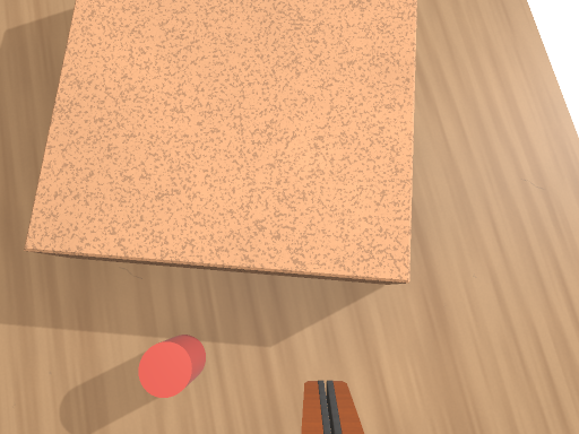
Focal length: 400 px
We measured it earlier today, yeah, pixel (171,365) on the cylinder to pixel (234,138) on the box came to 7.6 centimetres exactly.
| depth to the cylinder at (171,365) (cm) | 12.6 |
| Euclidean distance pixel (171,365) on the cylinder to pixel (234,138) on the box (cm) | 7.6 |
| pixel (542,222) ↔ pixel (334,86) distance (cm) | 9.9 |
